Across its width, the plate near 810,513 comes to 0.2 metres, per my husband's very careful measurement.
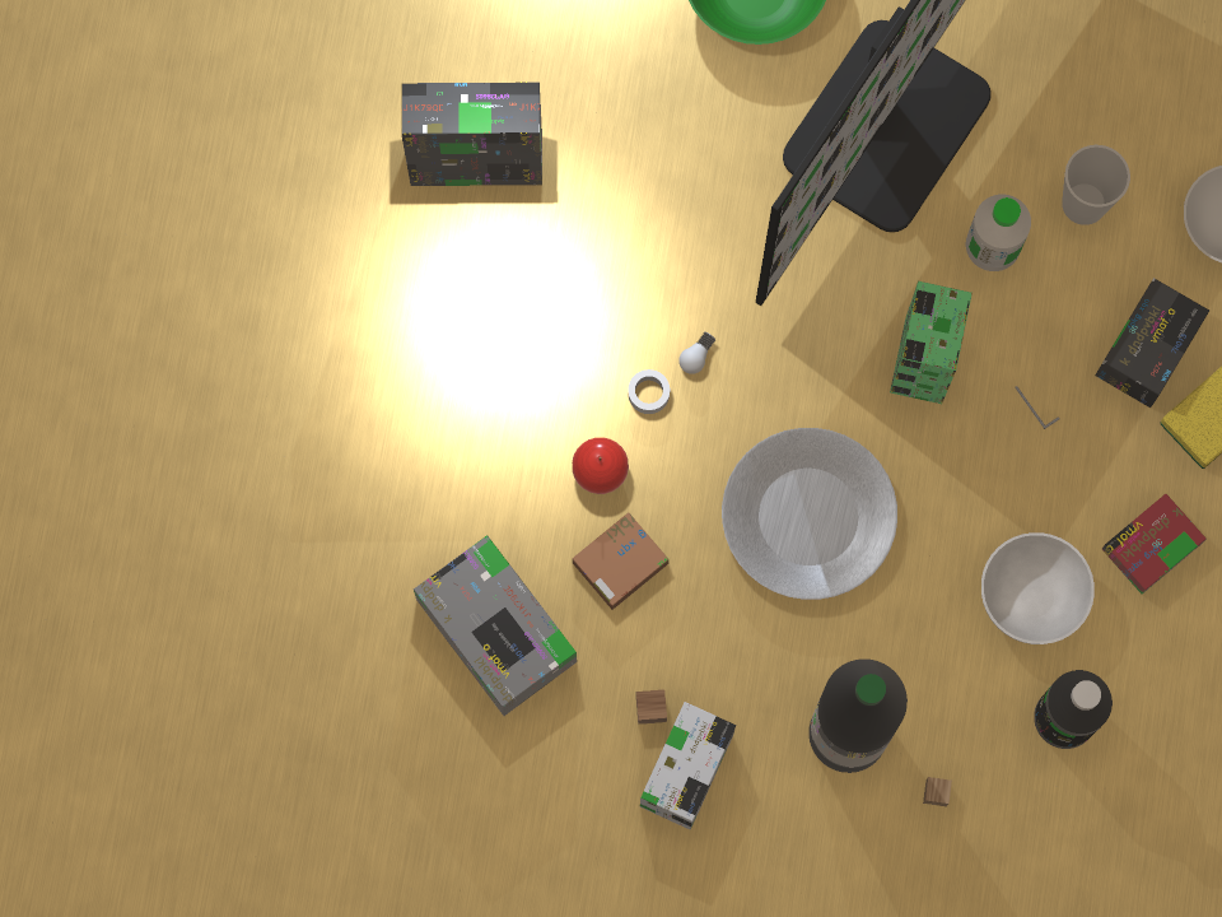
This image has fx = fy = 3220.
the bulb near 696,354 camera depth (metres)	3.7
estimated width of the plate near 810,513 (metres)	0.2
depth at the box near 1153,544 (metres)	3.7
